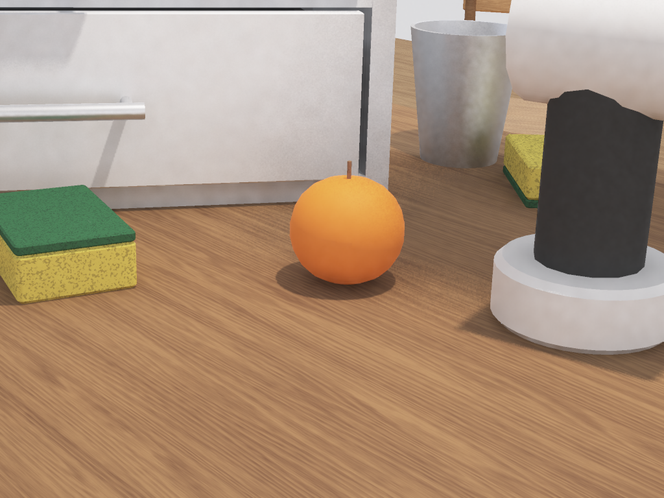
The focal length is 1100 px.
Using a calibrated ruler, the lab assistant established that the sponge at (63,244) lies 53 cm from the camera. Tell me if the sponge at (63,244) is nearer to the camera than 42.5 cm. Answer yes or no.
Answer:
No
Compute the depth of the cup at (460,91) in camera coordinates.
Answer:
Around 77.1 cm
